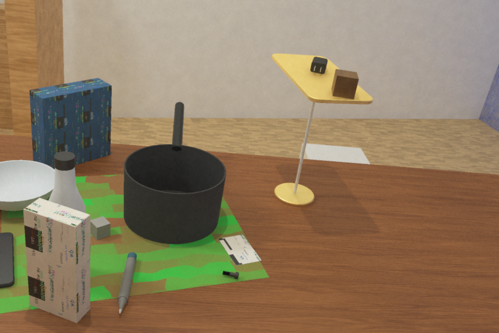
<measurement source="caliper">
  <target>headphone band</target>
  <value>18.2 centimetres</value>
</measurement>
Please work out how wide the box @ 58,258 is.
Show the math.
Distance ≈ 81.9 cm
Endpoints: (26, 260), (90, 260)
Apparent size = 90 - 26 = 64 px
Focal length ≈ 550 px
True size = distance × apparent size / focal length = 81.9 × 64 / 550 = 9.5 cm
